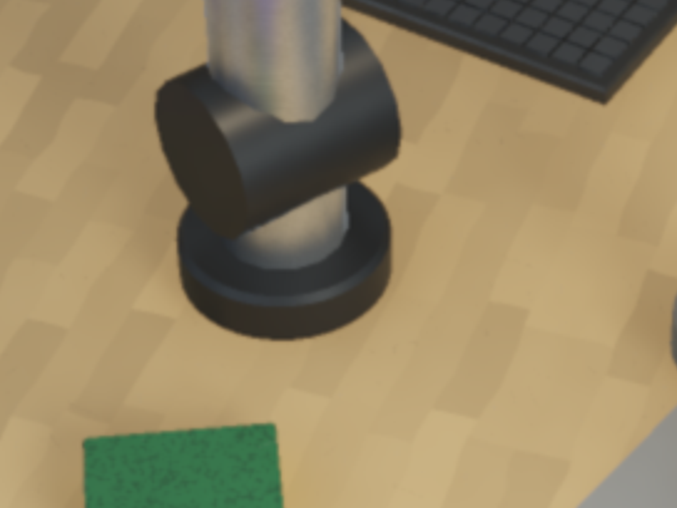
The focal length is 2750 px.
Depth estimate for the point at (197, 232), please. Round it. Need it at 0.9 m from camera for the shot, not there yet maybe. 1.6 m.
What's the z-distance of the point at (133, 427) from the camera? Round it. 1.5 m.
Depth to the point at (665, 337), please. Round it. 1.6 m.
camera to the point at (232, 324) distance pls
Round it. 1.6 m.
